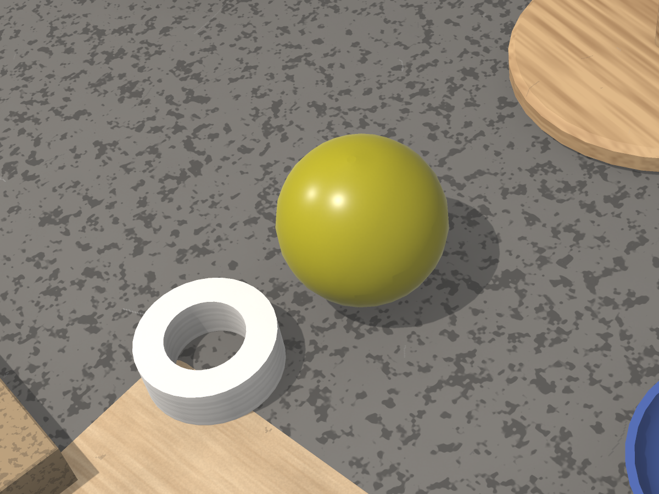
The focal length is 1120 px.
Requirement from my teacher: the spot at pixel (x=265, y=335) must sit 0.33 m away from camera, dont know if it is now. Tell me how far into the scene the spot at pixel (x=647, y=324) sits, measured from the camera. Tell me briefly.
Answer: The depth at the spot at pixel (x=647, y=324) is 0.423 m.
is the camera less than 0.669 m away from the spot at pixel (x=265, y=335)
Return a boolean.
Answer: True
